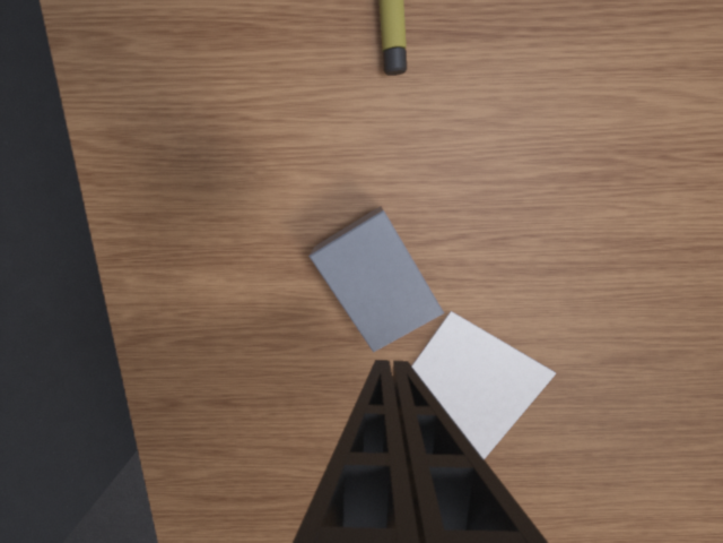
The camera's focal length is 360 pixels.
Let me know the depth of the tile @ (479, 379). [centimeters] 21.9
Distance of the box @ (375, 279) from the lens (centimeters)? 17.8
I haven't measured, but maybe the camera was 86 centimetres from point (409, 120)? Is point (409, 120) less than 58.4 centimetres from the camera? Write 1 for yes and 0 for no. 1
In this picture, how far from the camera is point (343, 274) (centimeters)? 17.7
